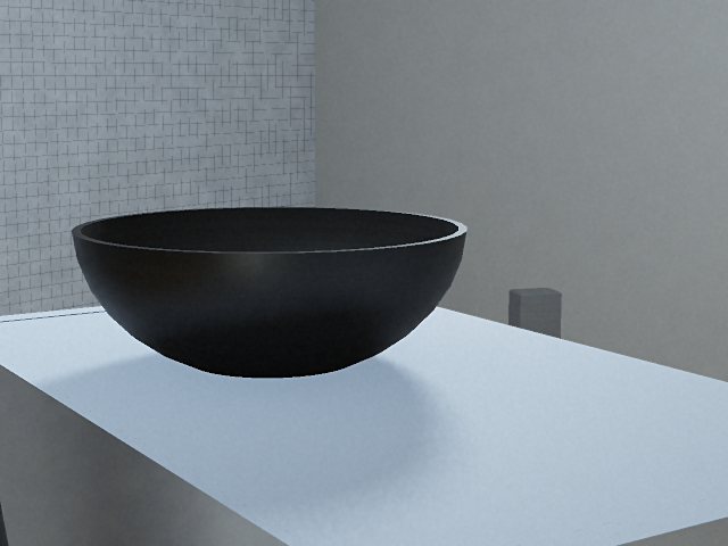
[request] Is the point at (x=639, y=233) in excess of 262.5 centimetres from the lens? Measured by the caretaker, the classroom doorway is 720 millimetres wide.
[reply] Yes.
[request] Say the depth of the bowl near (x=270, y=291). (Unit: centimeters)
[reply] 39.9 centimetres.
